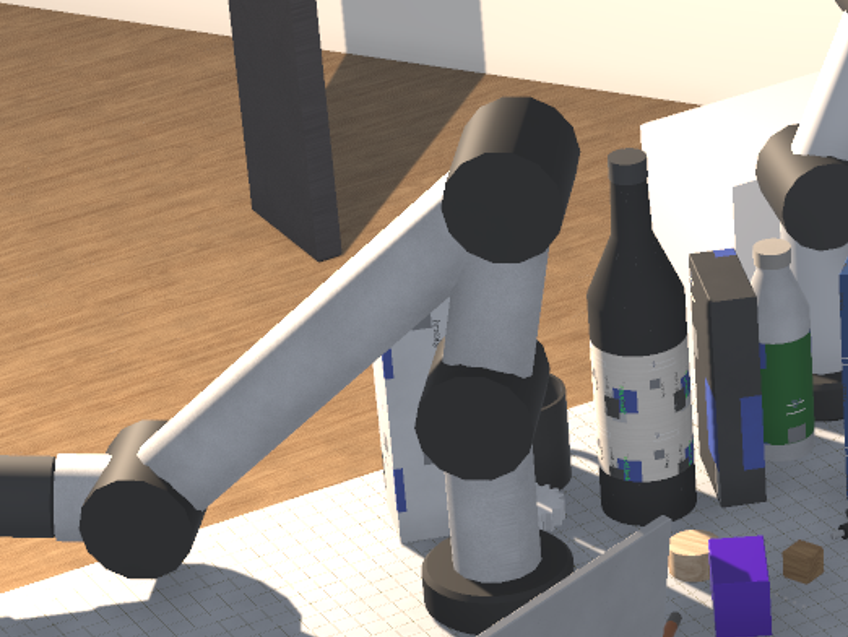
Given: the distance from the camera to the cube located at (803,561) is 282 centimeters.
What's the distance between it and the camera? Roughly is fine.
282 centimeters

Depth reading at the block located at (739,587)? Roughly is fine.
276 centimeters

